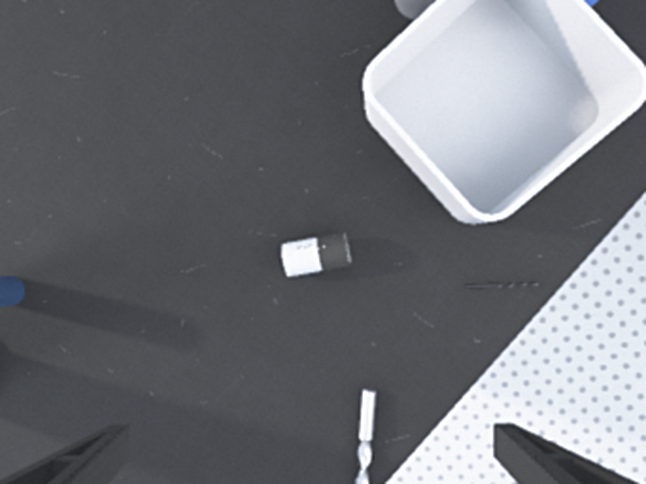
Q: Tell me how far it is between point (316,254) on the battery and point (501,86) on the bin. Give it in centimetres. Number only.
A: 18.8
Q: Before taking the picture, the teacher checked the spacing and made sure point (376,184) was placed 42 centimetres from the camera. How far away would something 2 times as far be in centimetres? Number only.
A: 84
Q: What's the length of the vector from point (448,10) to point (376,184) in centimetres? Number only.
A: 13
